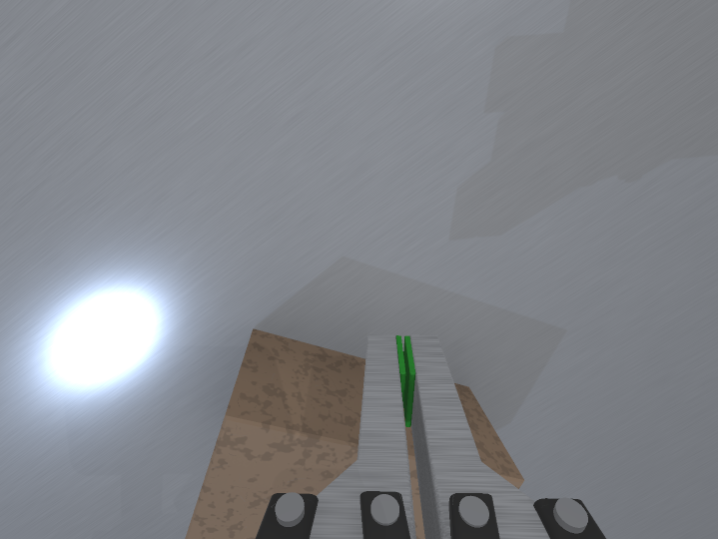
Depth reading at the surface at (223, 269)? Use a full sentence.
In camera coordinates, the surface at (223, 269) has a depth of 14.7 cm.
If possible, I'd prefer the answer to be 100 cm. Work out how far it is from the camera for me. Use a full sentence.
The z-distance from the camera to the surface at (223, 269) is 14.7 cm.
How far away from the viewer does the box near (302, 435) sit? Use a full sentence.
The range from the camera to the box near (302, 435) is 11.3 cm.
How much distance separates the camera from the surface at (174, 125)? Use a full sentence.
The depth of the surface at (174, 125) is 12.8 cm.
